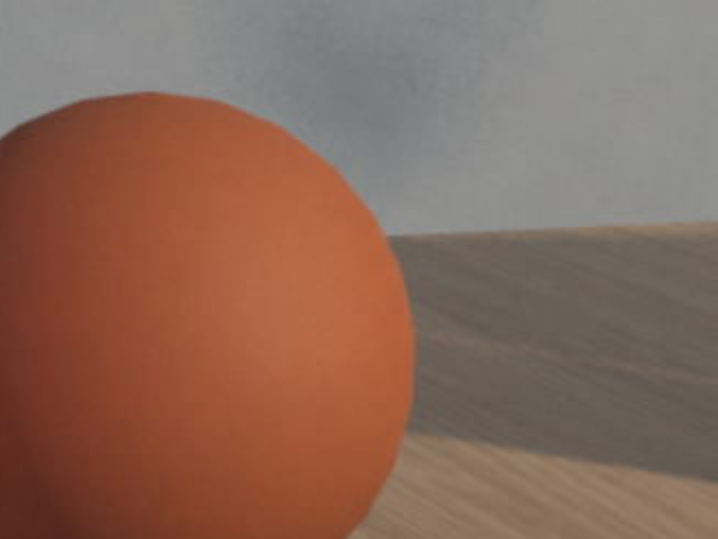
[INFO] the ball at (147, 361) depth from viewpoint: 41.9 cm.
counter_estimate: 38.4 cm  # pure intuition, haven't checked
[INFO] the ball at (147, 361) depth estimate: 41.9 cm.
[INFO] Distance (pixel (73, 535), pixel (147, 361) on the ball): 2.4 cm.
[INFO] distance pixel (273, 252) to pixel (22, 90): 366.6 cm.
